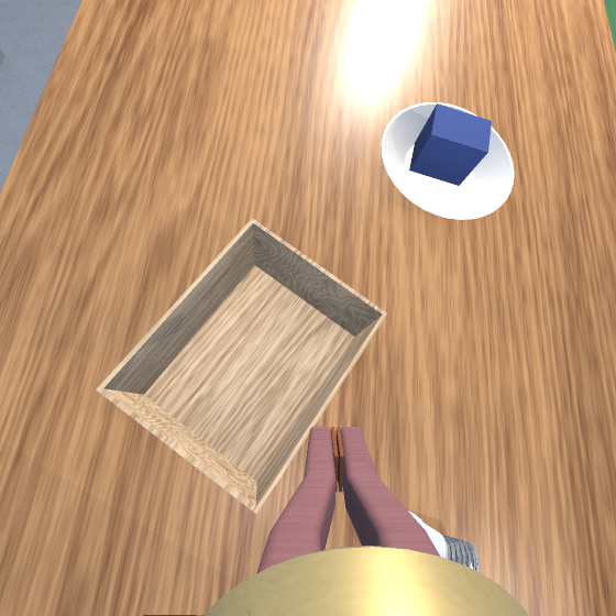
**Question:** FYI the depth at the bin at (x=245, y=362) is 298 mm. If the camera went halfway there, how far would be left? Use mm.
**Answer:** 149

